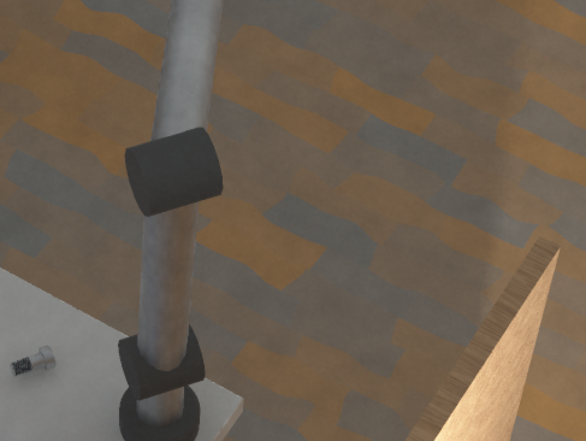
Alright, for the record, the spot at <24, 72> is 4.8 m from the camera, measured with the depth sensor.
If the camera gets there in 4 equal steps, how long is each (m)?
1.2 m

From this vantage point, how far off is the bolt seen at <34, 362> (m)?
3.41 m

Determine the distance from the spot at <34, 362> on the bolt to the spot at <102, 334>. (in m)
0.11 m

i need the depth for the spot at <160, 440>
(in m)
3.33 m

